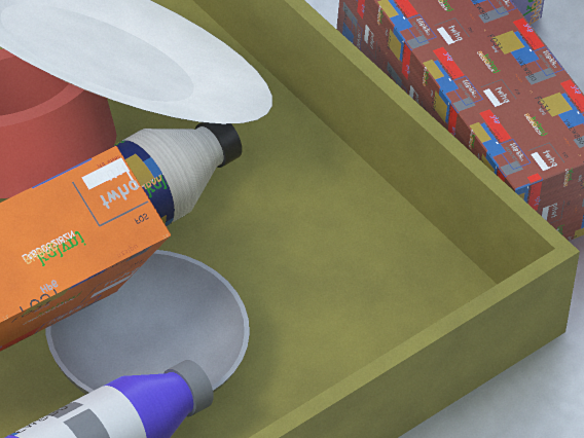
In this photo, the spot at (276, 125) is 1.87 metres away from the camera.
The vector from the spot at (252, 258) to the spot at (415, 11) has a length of 0.14 metres.
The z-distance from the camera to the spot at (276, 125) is 1.87 metres.
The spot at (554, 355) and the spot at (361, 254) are 0.1 metres apart.
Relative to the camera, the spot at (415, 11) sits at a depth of 1.85 metres.
